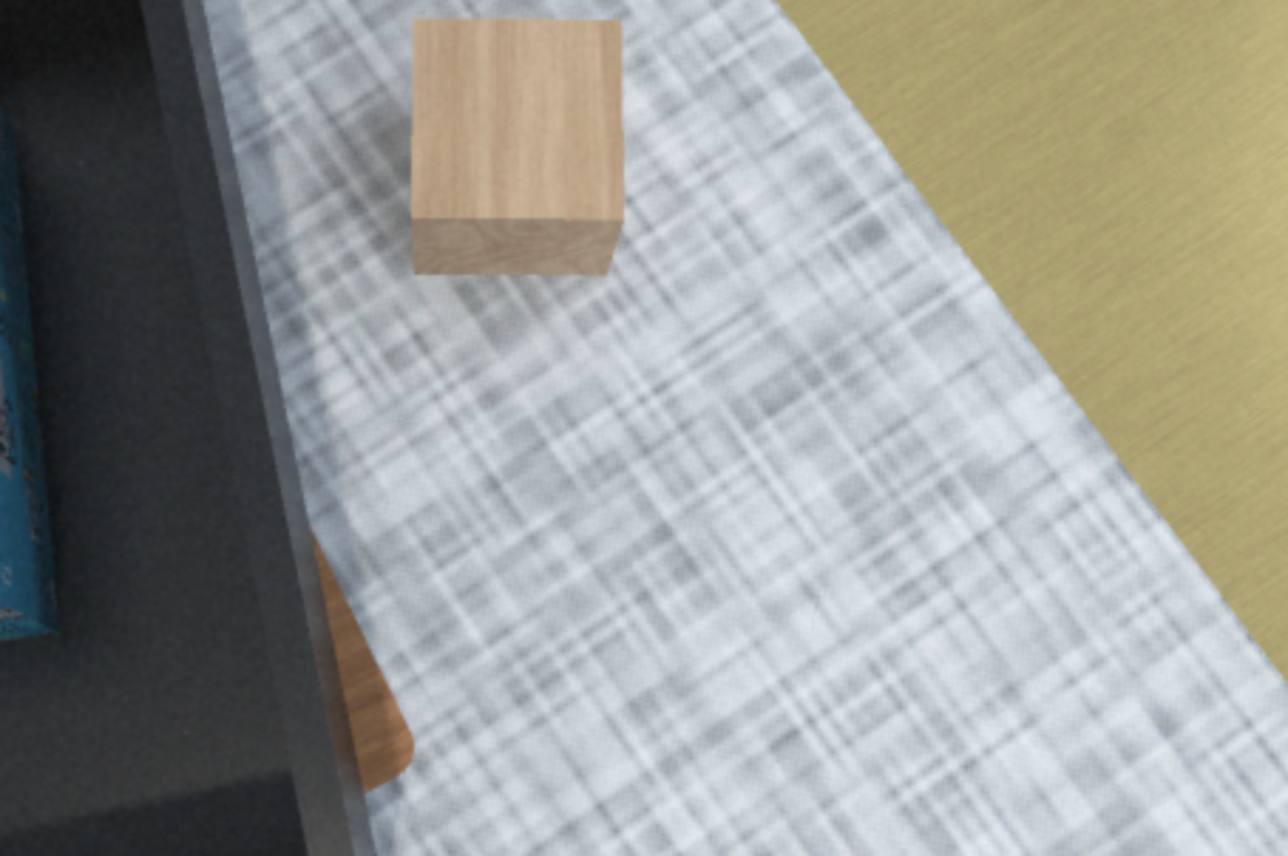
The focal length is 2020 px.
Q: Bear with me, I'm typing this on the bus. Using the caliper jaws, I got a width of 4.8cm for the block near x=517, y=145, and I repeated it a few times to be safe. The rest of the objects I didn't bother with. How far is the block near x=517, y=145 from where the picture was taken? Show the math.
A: Actual size = 4.8 cm (as stated)
Edge pixels: (412, 145), (622, 145)
Size in pixels = 622 − 412 = 210 px
Depth = focal length × actual size / size in pixels = 2020 × 4.8 / 210 = 46.2 cm
